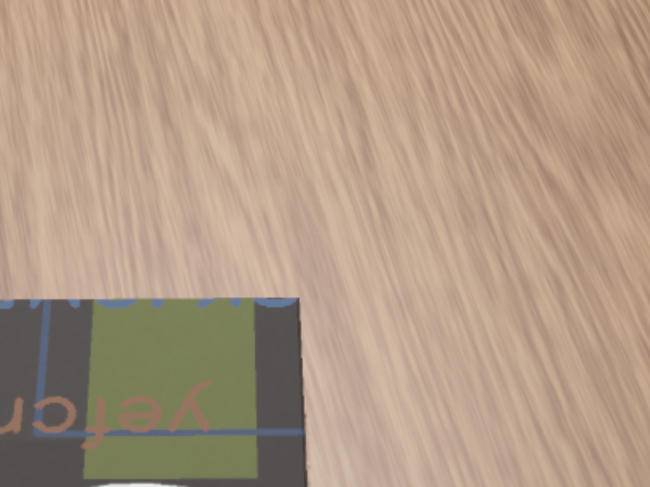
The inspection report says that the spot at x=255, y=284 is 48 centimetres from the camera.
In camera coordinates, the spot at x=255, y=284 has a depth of 48 centimetres.
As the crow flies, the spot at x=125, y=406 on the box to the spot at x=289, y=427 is 4 centimetres.
